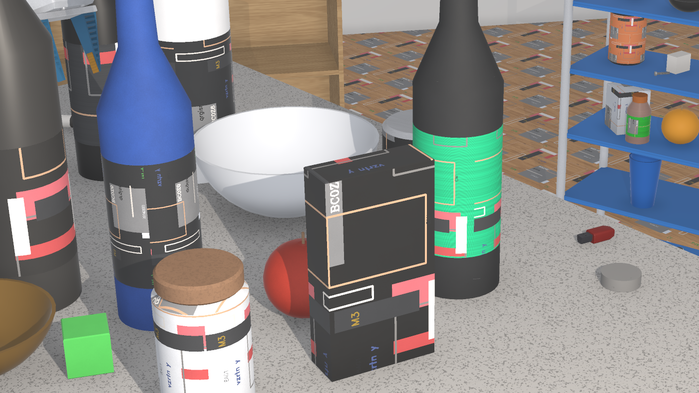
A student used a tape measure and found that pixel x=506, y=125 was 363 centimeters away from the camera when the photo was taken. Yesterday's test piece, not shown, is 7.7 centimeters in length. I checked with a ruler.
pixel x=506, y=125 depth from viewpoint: 363 centimeters
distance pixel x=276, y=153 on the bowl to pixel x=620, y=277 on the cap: 41 centimeters
